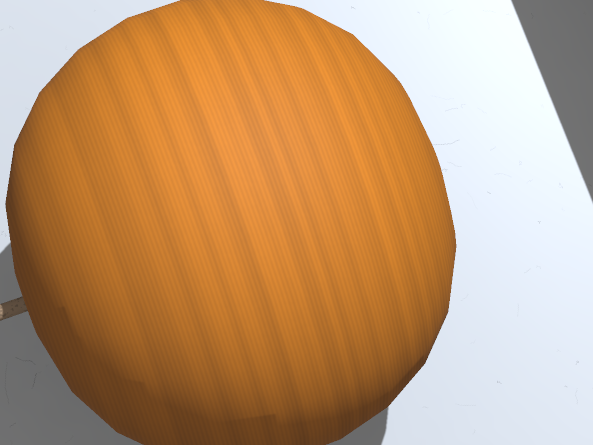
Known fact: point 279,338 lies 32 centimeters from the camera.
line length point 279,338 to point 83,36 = 9.9 centimeters
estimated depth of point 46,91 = 34.1 centimeters
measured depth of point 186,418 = 32.9 centimeters
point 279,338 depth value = 32 centimeters
